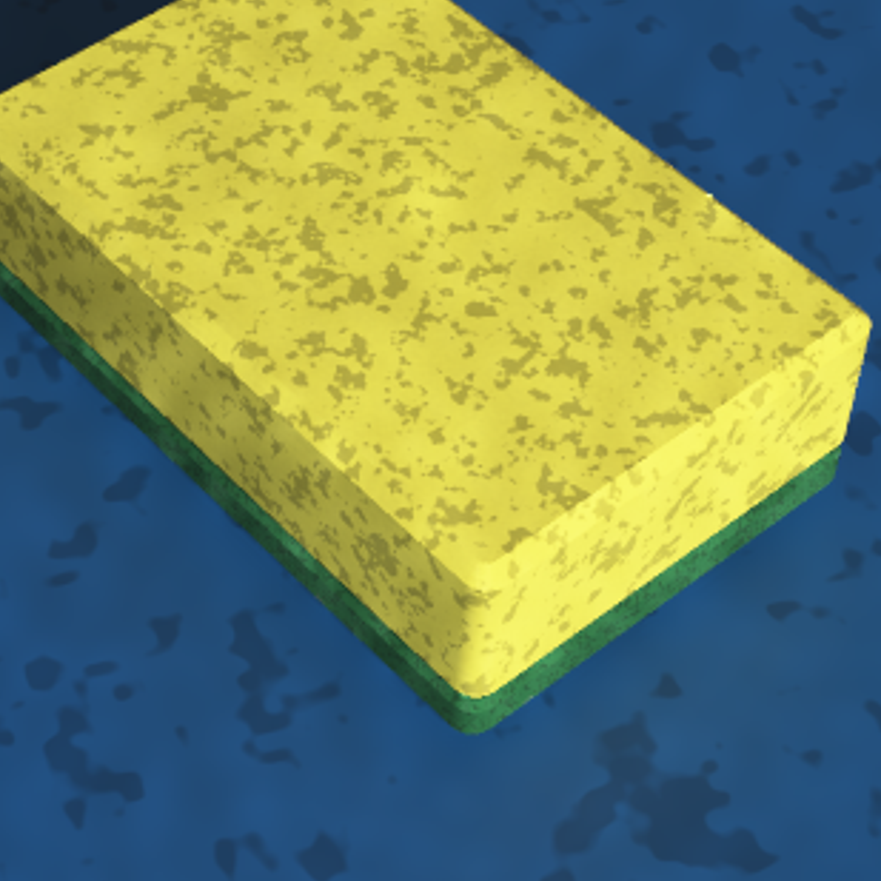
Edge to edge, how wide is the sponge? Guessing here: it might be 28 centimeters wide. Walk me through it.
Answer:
Distance ≈ 33.0 cm
Edge pixels: (211, 494), (583, 104)
Size in pixels = sqrt((583 - 211)^2 + (494 - 104)^2) = 539 px
Focal length ≈ 2800 px
True size = distance * size in pixels / focal length = 33.0 * 539 / 2800 = 6.4 cm
